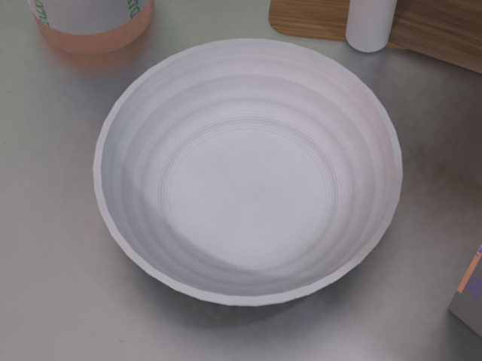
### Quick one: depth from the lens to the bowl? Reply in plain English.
37.8 centimetres.

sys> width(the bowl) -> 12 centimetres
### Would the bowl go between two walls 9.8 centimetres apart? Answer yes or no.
No

